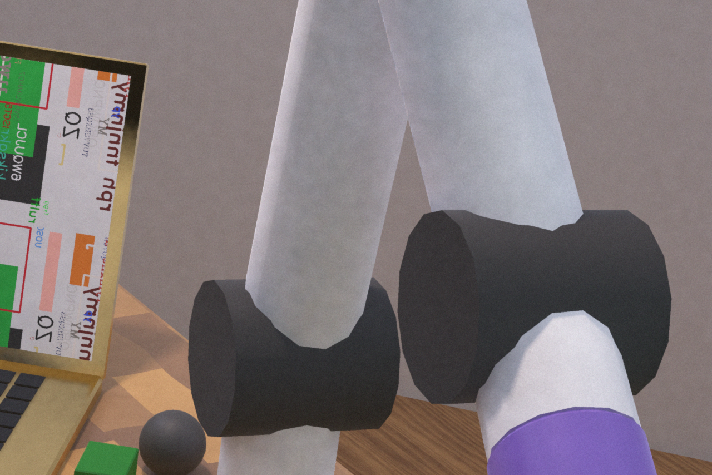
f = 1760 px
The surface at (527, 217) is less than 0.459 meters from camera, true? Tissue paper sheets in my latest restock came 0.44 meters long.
No
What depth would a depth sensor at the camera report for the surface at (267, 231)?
0.834 meters or so.
